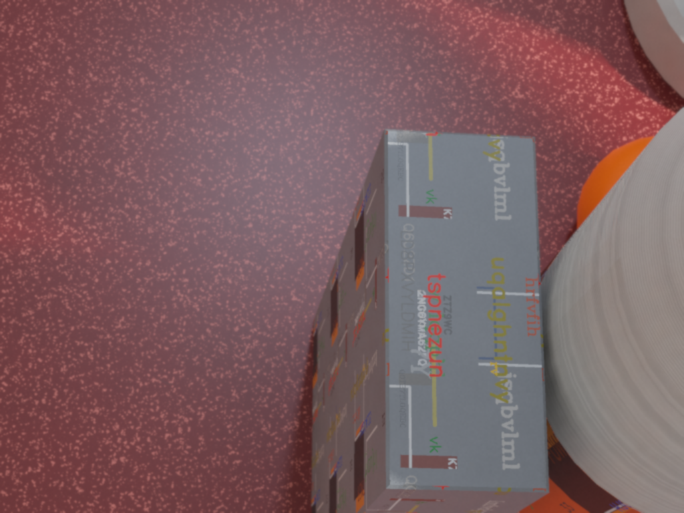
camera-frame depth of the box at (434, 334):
0.342 m.
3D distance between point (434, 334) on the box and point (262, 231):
0.2 m.
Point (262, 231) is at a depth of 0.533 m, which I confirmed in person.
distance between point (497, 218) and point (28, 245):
0.226 m.
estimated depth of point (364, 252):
0.387 m.
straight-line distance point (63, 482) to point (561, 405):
0.214 m.
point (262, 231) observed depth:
0.533 m.
